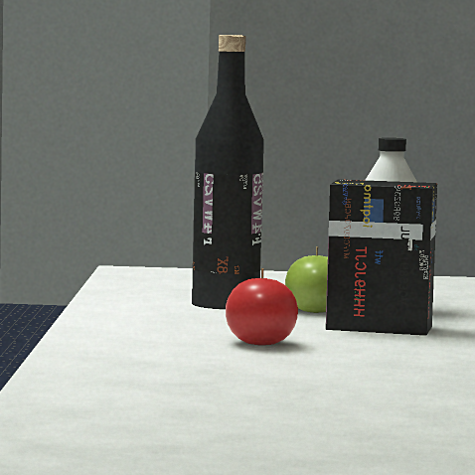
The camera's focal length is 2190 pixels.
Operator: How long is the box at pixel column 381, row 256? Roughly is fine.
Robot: about 16 cm
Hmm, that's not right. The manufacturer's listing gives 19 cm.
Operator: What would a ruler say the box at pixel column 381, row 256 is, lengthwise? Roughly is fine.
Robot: 19 cm
